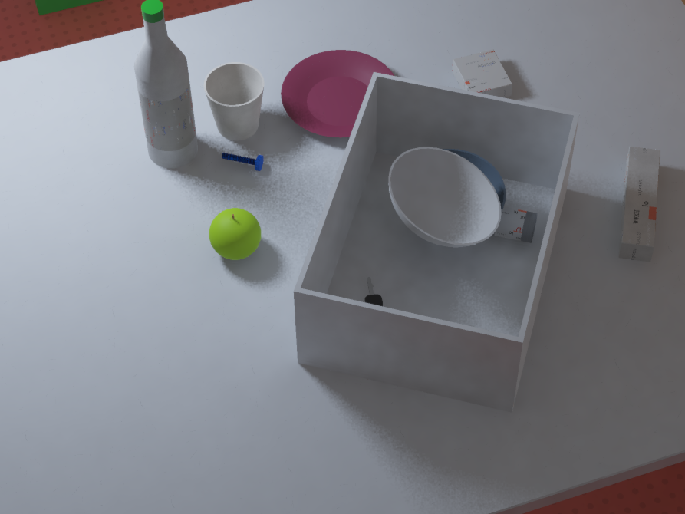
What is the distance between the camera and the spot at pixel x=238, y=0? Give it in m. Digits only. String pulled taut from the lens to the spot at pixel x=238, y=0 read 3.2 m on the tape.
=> 3.2
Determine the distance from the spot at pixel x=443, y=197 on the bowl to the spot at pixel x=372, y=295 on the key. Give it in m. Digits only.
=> 0.15
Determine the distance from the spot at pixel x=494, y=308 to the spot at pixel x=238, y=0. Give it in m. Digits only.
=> 1.54
